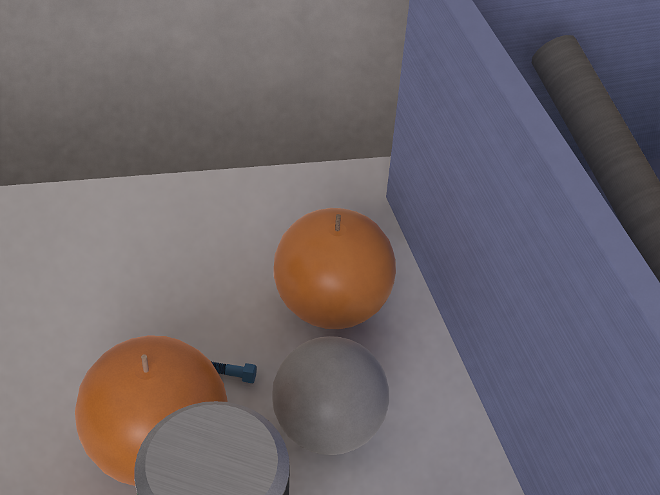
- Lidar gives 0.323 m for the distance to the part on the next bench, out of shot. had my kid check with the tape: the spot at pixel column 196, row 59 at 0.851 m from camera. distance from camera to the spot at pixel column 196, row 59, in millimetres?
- 851 millimetres
